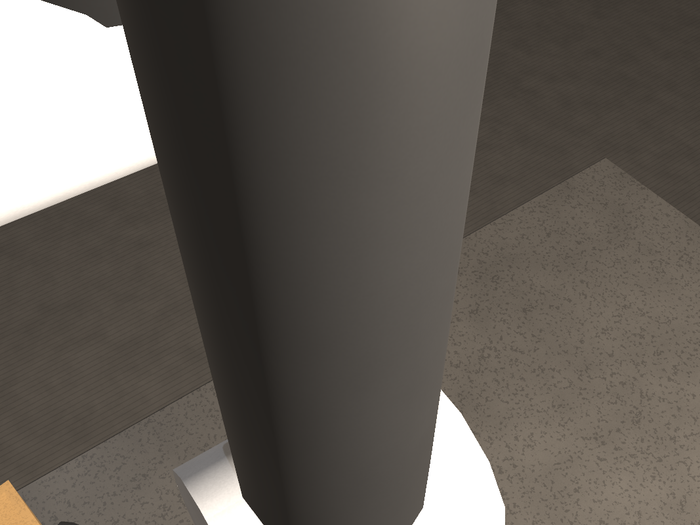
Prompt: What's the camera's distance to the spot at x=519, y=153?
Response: 196.5cm.

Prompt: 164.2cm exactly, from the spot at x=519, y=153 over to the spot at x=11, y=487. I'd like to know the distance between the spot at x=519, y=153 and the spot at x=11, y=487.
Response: Straight line: 164.2cm.

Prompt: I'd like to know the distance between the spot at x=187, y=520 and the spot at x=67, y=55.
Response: 36.9cm

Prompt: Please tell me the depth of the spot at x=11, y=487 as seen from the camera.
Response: The depth is 39.4cm.

